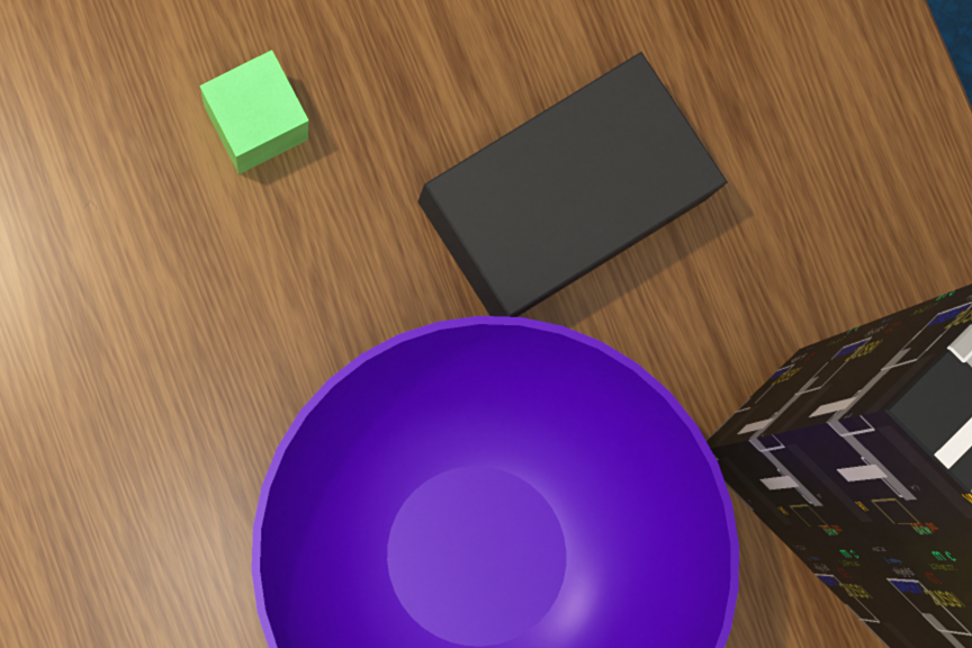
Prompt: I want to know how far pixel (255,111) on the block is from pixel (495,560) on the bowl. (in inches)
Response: approximately 7.9 inches

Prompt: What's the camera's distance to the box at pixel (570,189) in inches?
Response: approximately 25.2 inches

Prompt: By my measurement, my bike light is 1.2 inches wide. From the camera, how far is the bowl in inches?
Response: approximately 25.9 inches

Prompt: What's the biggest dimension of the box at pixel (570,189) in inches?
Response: approximately 4.1 inches

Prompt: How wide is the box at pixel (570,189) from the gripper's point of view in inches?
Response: approximately 2.4 inches

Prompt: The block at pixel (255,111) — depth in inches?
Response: approximately 25.6 inches

